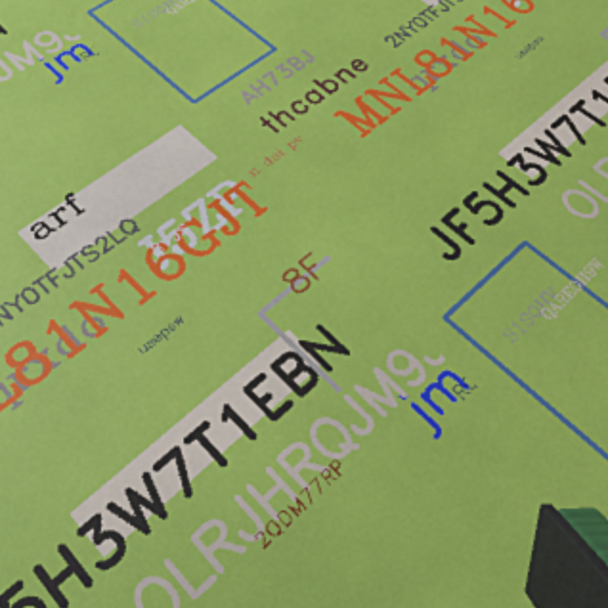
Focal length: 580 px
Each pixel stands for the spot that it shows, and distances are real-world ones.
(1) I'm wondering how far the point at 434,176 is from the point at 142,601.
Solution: 14.2 centimeters
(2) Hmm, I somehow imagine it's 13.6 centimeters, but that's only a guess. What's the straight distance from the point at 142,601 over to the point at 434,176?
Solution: 14.2 centimeters
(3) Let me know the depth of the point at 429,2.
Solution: 22 centimeters
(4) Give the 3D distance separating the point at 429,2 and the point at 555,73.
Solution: 5.1 centimeters
